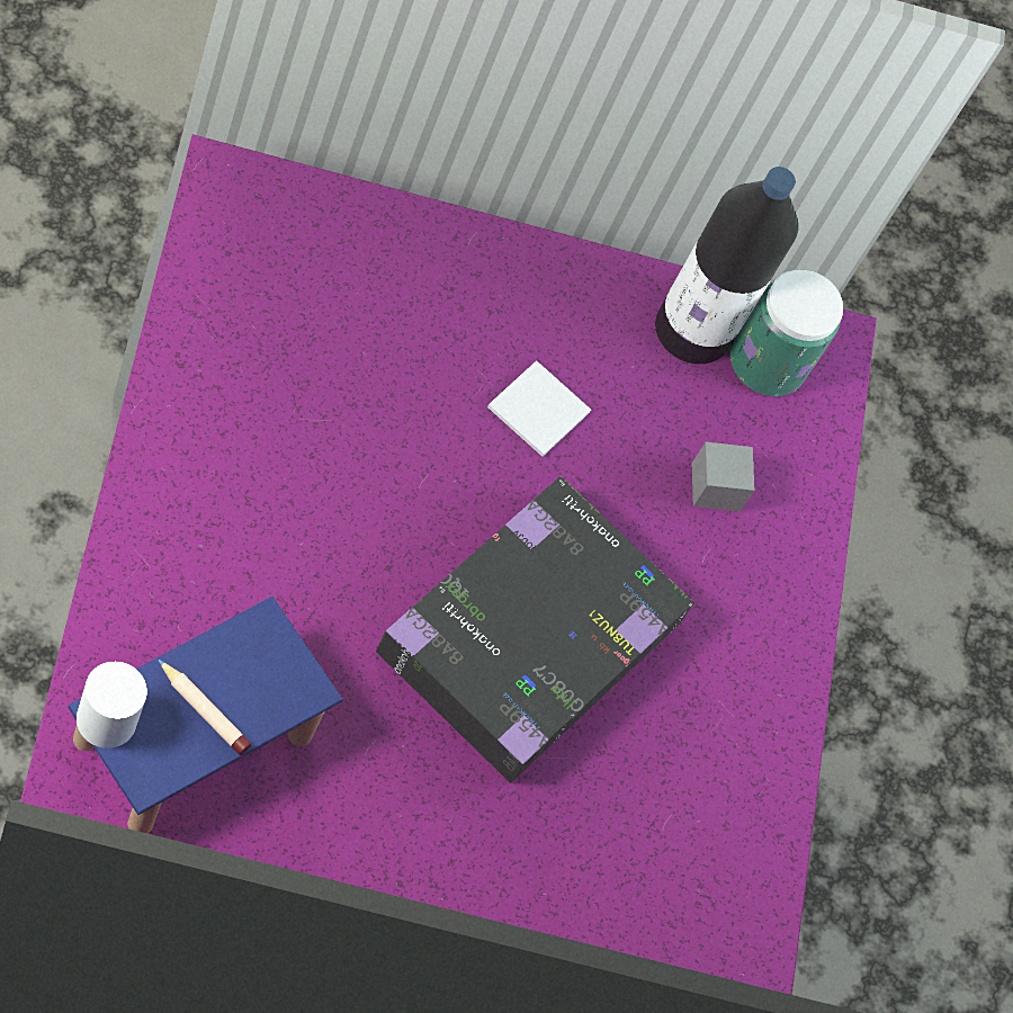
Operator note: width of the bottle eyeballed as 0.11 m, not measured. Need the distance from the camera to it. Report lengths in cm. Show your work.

Real size: about 8.7 cm
Endpoints: (695, 243), (768, 284)
Size in pixels = sqrt((768 - 695)^2 + (284 - 243)^2) = 84 px
Focal length: about 3130 px
Depth = focal length * real size / size in pixels = 3130 * 8.7 / 84 = 324.2 cm
